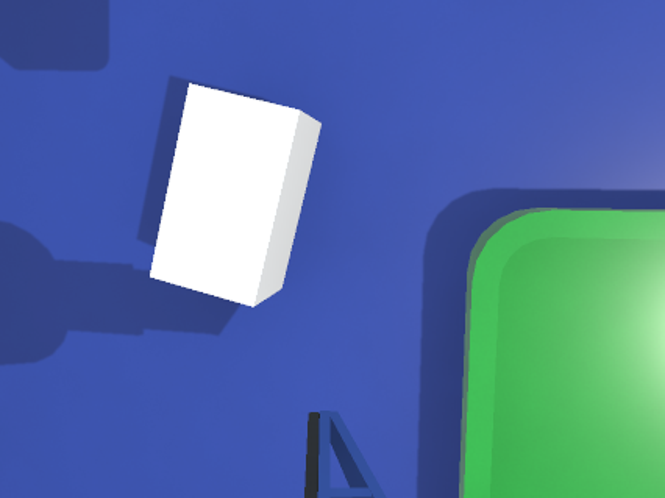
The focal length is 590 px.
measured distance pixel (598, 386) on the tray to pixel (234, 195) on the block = 4 in
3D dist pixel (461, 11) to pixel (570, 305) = 3 in
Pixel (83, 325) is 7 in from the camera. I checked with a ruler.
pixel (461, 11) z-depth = 6 in
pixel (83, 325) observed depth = 7 in
